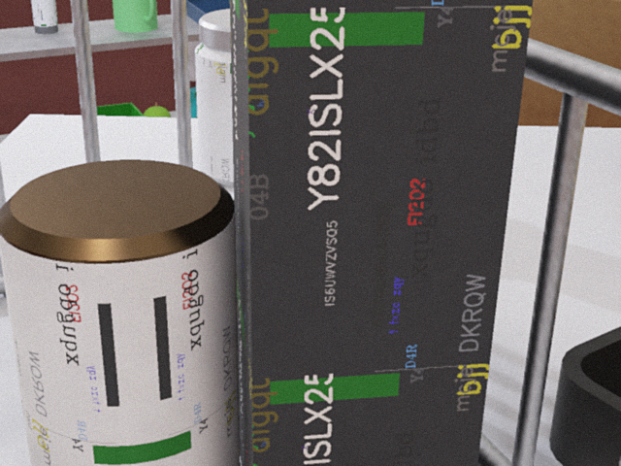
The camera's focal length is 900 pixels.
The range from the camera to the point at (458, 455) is 271 mm.
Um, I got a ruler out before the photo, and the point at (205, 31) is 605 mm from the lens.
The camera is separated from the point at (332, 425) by 285 mm.
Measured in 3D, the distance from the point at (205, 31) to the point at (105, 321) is 383 mm.
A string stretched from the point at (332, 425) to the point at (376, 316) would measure 41 mm.
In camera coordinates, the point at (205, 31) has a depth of 605 mm.
